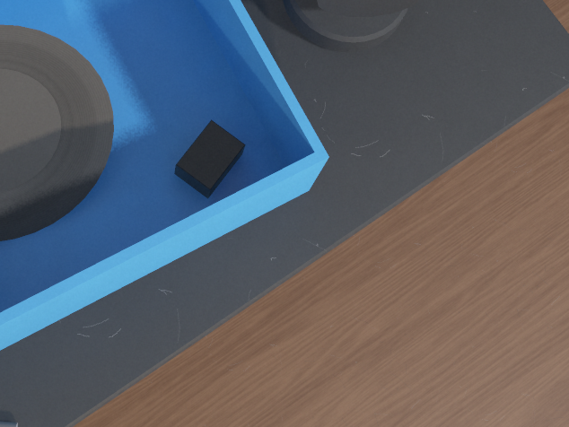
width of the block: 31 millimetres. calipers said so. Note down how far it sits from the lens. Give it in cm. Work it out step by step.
Physical size ≈ 3.1 cm (your figure)
Endpoints: (191, 144), (227, 172)
Size in the image = √((227 − 191)² + (172 − 144)²) = 46 px
Focal length ≈ 1260 px
Depth = focal length × physical size ÷ size in the image = 1260 × 3.1 ÷ 46 = 84.9 cm
